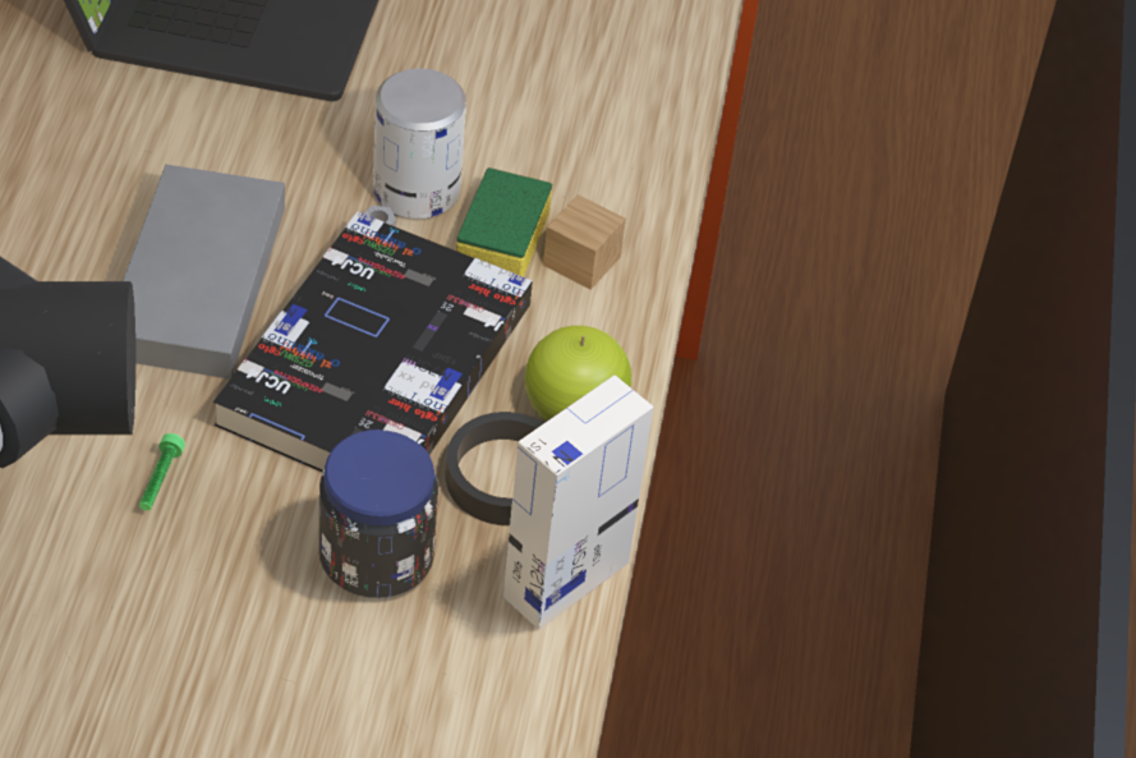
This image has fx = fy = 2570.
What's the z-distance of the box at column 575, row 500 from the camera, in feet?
5.9

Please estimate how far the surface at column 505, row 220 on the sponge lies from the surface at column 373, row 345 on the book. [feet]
0.6

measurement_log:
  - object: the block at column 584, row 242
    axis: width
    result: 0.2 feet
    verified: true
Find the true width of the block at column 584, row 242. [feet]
0.2

